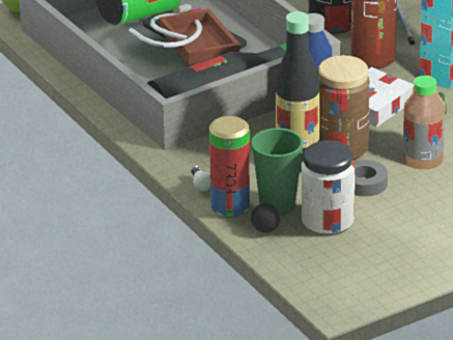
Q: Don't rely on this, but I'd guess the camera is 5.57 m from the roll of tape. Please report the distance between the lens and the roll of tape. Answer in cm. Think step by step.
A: Physical size ≈ 4.5 cm
Endpoints: (354, 178), (387, 177)
Size in the image = sqrt((387 - 354)^2 + (178 - 177)^2) = 33 px
Focal length ≈ 2930 px
Distance = focal length * physical size / size in the image = 2930 * 4.5 / 33 = 399.5 cm
